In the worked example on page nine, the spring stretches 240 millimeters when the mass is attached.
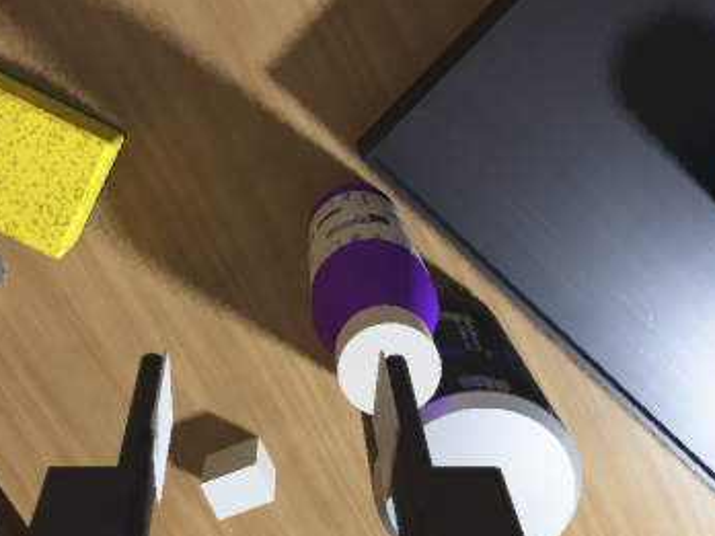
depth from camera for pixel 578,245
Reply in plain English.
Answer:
Looks like 359 millimeters.
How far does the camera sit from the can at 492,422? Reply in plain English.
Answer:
Its depth is about 264 millimeters.
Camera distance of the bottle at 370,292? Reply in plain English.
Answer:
Maybe 235 millimeters.
